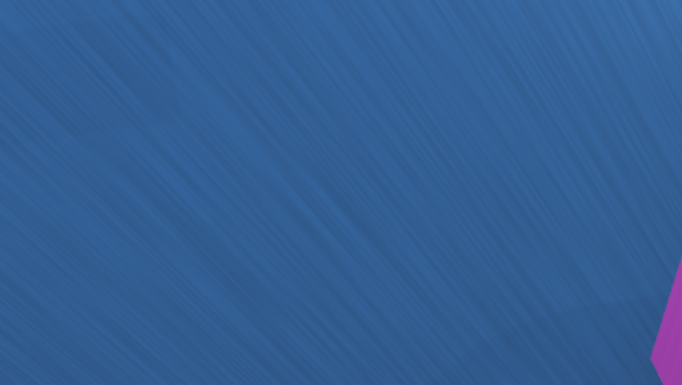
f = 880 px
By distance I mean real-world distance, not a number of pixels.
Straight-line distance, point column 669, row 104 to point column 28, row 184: 127mm.
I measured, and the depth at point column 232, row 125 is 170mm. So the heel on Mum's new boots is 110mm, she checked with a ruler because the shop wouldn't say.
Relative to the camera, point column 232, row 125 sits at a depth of 170mm.
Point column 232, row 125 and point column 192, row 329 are 50mm apart.
